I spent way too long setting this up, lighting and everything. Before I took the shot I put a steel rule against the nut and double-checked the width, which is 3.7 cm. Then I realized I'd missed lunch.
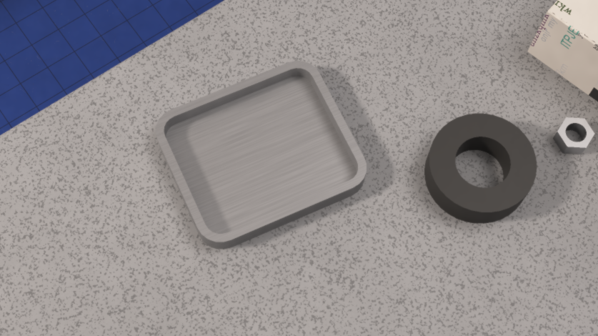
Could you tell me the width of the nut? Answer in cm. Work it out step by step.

Actual span ≈ 3.7 cm, as given
Answer: 3.7 cm
